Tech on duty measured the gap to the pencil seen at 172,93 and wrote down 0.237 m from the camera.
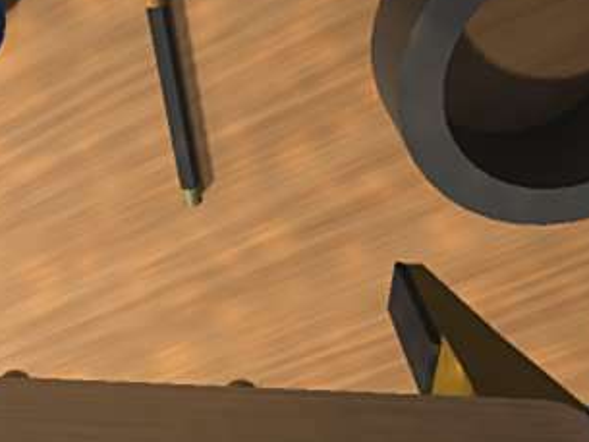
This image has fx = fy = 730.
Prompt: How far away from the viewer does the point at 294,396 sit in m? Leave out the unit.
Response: 0.091

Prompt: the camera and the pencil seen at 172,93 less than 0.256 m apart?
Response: Yes

